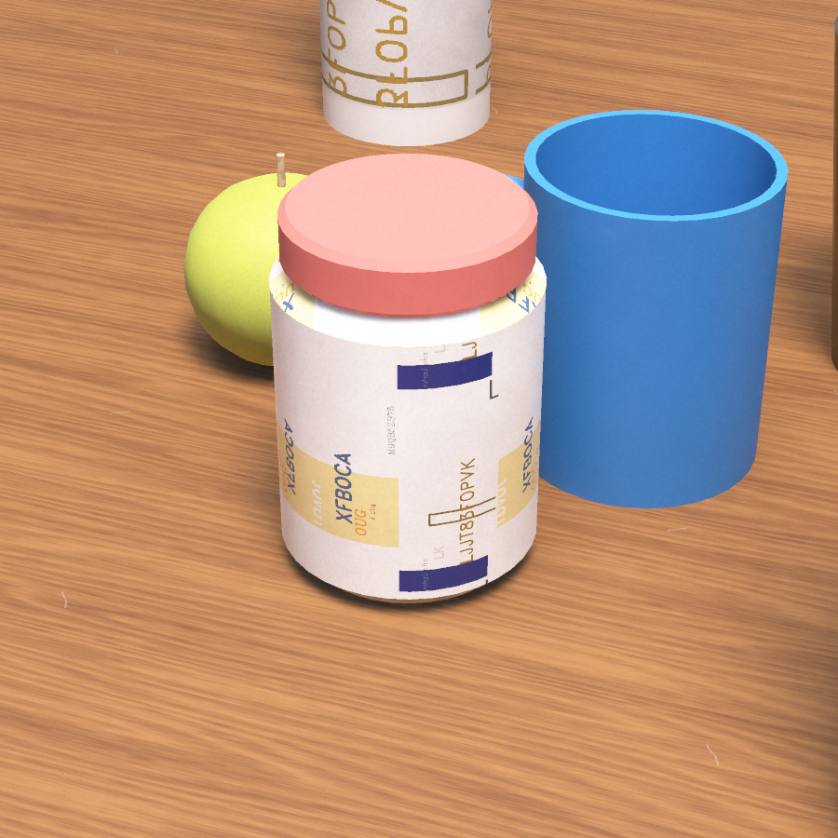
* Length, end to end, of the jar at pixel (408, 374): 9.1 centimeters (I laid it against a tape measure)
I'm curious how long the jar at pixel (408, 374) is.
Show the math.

Real size ≈ 9.1 cm (from the question)
There's nothing to calculate: the length is 9.1 cm.
